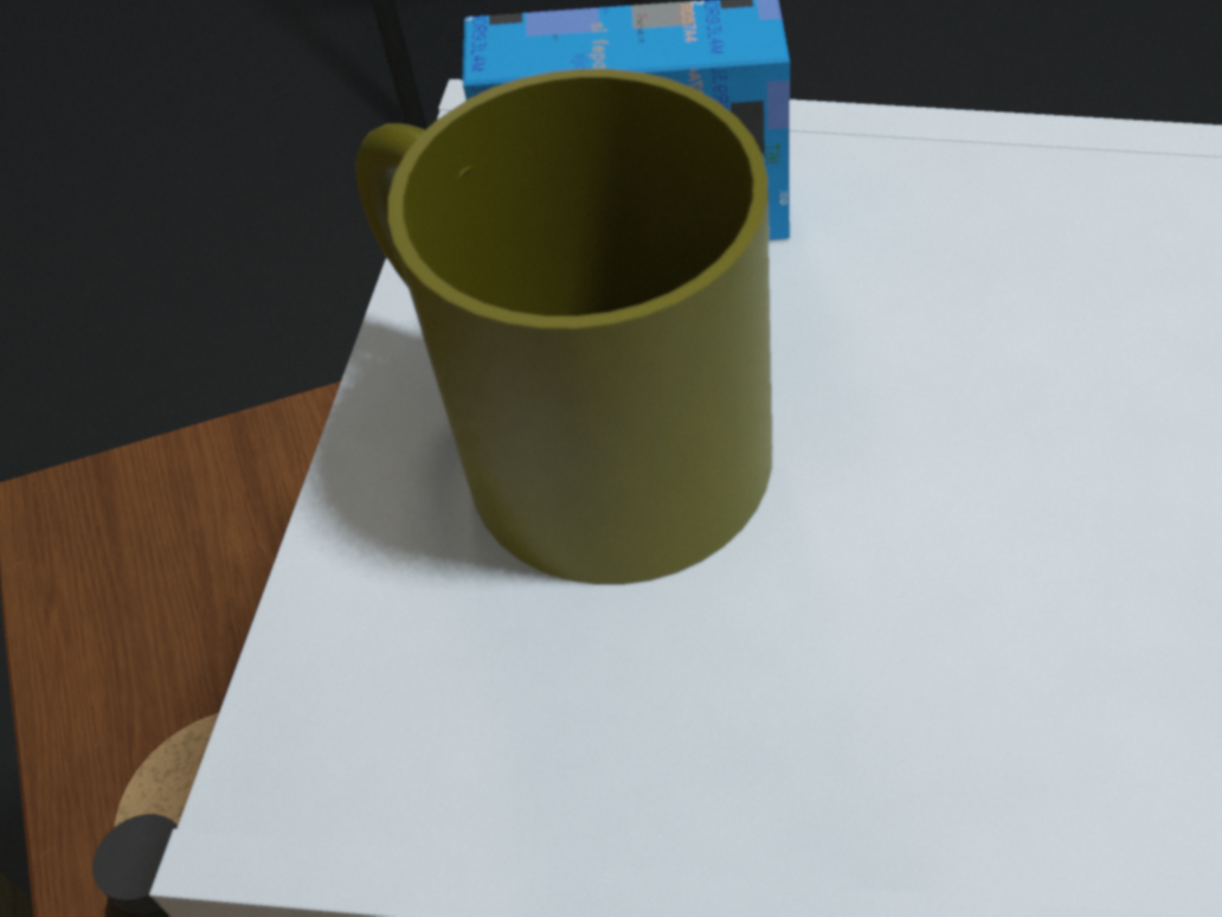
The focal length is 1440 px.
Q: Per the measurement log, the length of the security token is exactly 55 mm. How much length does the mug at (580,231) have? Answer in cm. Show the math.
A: Distance from the camera ≈ 33.5 cm
Edges: (526, 77), (694, 564)
Apparent size = √((694 - 526)² + (564 - 77)²) = 515 px
True size = distance from the camera × apparent size / focal length = 33.5 × 515 / 1440 = 12.0 cm
